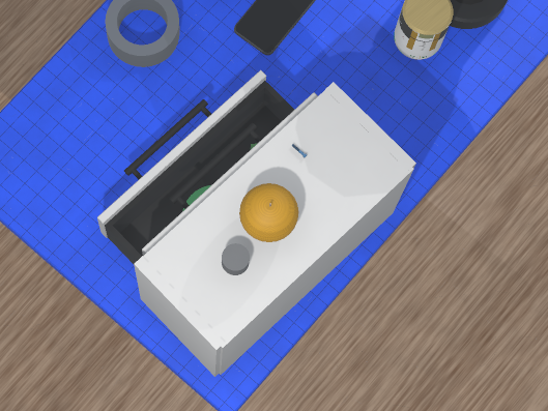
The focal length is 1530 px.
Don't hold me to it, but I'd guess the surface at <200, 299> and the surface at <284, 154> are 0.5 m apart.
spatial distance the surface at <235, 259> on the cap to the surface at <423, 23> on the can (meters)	0.5
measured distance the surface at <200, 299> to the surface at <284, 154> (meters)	0.2
